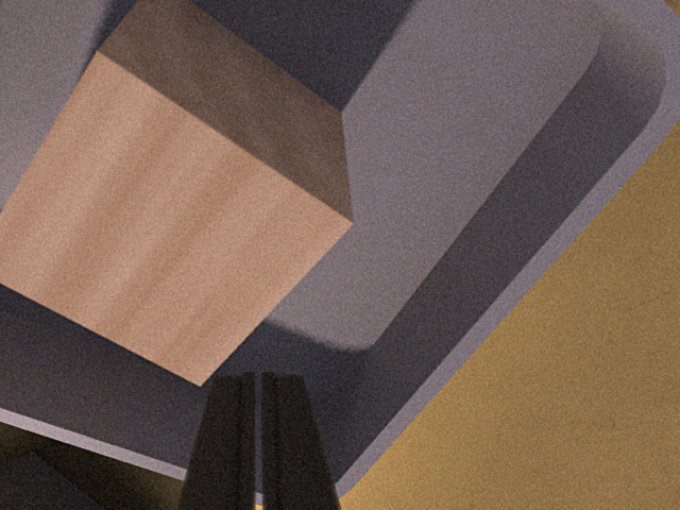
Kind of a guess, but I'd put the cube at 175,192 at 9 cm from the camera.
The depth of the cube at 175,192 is 13 cm.
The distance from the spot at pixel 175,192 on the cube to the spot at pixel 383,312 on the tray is 10 cm.
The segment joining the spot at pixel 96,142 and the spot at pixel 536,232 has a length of 10 cm.
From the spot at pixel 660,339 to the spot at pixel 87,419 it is 18 cm.
